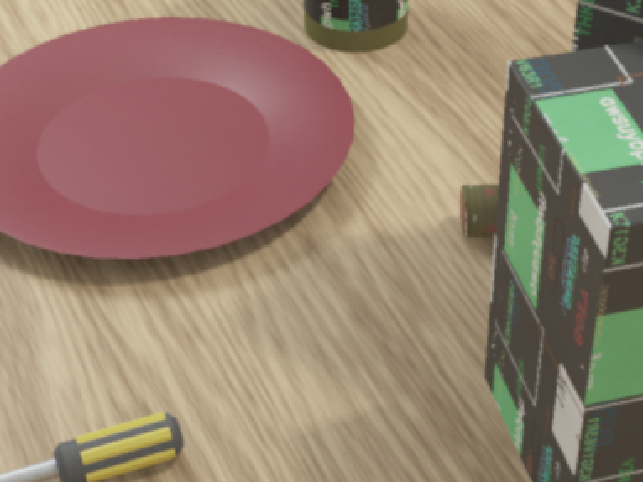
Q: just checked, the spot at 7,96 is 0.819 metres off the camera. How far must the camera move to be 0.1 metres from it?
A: 0.719 metres
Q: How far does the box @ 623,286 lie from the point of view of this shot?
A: about 0.482 metres
